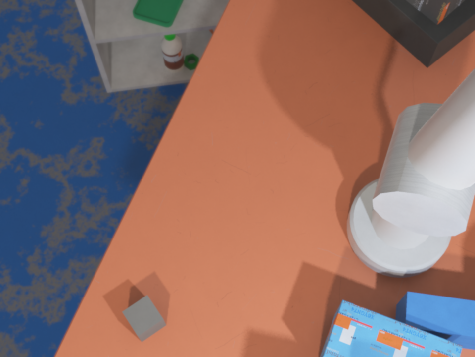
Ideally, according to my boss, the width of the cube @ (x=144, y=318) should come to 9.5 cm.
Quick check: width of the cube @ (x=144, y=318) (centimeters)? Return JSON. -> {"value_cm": 3.4}
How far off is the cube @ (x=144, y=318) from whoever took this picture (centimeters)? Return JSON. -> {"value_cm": 80.3}
